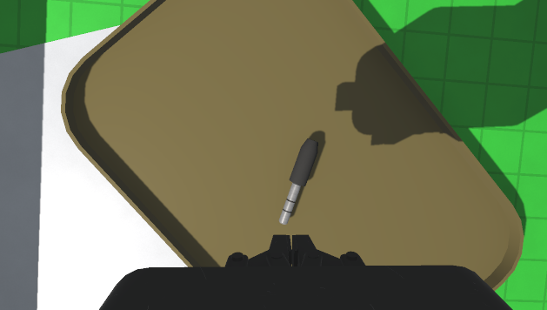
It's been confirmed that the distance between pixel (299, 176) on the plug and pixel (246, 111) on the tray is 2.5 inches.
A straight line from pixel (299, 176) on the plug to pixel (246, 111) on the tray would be 2.5 inches long.
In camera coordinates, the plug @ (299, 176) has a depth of 10.7 inches.
